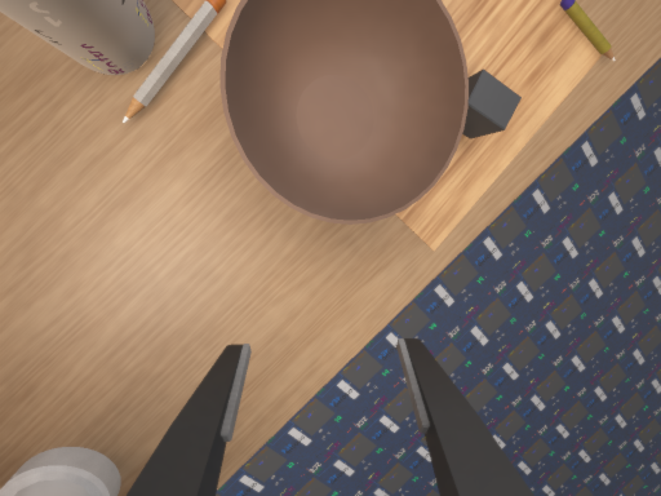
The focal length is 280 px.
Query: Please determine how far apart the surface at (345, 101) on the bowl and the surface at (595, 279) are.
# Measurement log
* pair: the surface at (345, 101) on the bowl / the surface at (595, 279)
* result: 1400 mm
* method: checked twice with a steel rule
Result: 1400 mm.
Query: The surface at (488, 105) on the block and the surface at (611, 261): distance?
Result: 1376 mm.
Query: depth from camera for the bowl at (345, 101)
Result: 178 mm.
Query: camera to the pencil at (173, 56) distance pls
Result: 152 mm.
